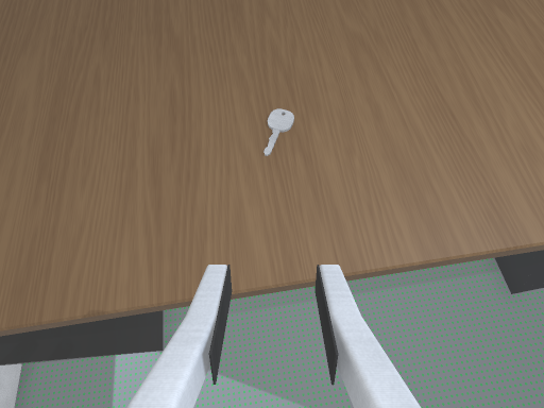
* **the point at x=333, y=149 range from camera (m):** 0.277
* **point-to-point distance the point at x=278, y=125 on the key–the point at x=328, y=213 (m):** 0.098
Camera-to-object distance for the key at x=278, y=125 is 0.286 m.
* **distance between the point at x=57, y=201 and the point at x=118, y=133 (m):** 0.083
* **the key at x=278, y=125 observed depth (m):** 0.286
